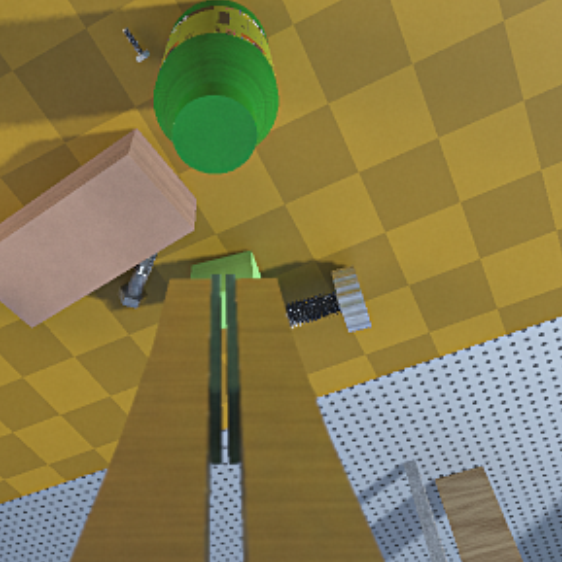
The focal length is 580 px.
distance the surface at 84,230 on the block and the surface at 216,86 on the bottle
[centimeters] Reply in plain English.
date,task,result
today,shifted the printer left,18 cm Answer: Just about 13.9 cm.
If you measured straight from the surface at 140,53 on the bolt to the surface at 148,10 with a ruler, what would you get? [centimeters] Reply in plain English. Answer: Close to 2 cm.
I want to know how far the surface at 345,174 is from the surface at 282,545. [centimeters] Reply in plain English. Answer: Just about 29.2 cm.
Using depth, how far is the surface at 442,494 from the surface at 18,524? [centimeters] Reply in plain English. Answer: It's about 136.6 cm.
